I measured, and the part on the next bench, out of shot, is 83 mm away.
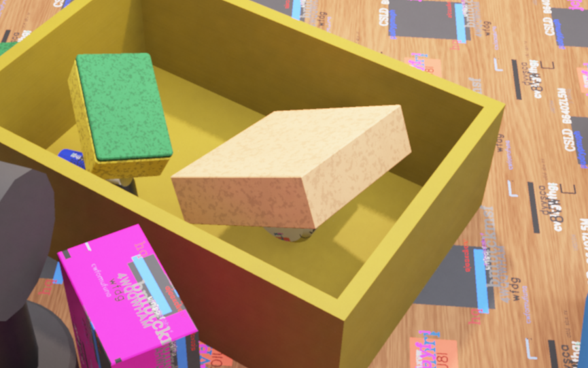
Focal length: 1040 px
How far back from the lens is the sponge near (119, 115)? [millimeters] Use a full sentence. The sponge near (119, 115) sits 842 mm from the camera.
